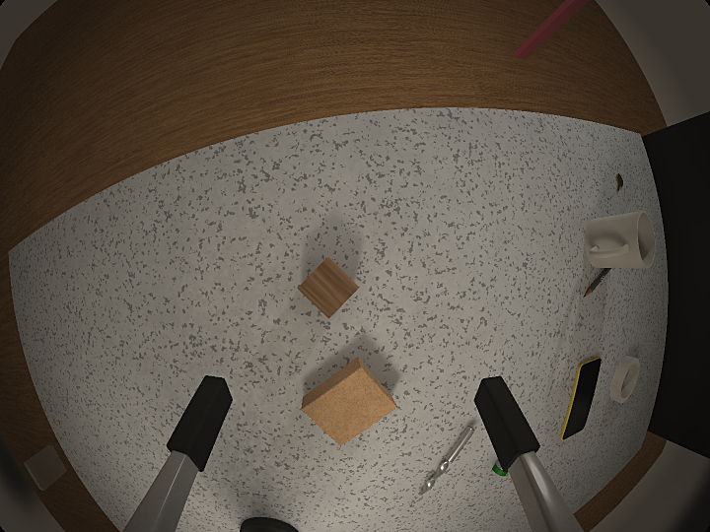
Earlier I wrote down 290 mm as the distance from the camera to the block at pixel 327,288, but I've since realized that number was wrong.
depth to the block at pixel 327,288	230 mm
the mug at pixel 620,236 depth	243 mm
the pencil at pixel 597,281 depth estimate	307 mm
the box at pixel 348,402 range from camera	241 mm
